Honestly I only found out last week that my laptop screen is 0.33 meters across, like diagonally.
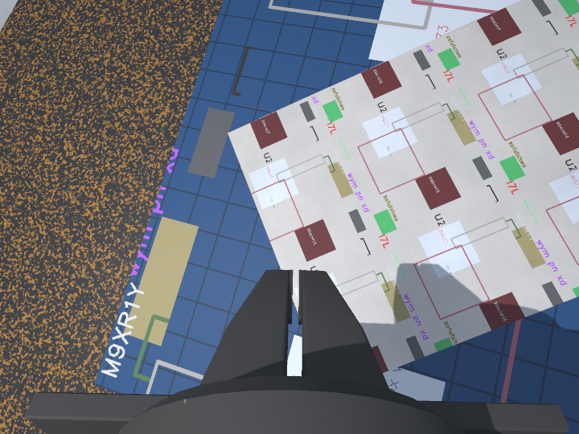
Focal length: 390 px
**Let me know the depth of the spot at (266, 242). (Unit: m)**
0.29

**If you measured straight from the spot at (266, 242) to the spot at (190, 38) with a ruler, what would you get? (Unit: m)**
0.19

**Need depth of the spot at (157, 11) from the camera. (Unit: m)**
0.35

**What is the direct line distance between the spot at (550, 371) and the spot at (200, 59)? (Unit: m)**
0.35

